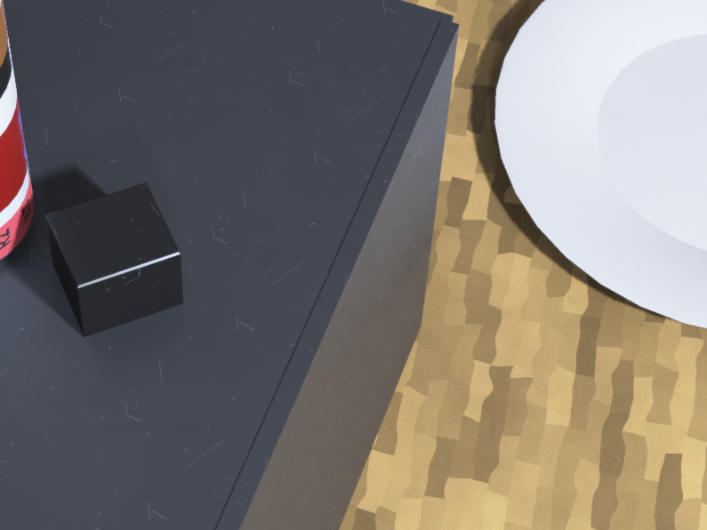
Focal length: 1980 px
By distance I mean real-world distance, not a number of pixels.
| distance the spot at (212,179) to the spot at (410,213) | 4 in |
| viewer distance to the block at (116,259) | 24 in |
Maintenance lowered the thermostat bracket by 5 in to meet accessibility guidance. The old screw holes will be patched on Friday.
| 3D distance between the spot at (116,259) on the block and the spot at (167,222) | 2 in |
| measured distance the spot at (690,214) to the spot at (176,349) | 14 in |
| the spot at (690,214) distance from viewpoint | 36 in |
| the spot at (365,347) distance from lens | 29 in |
